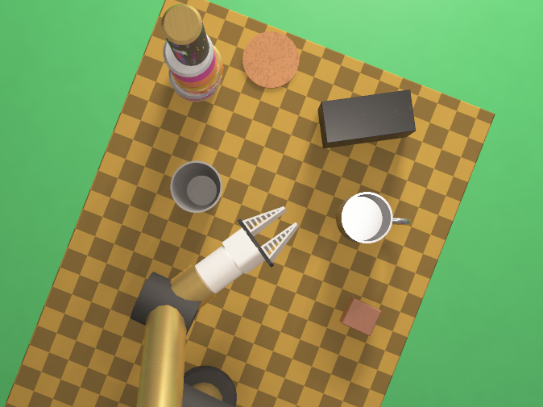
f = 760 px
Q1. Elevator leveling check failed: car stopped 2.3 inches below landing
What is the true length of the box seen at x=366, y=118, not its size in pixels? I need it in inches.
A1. 5.8 inches

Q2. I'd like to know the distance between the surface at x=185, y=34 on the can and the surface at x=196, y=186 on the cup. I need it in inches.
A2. 14.1 inches

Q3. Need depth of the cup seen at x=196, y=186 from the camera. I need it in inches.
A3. 50.7 inches

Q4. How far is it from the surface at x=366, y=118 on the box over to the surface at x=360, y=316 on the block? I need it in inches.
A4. 12.6 inches

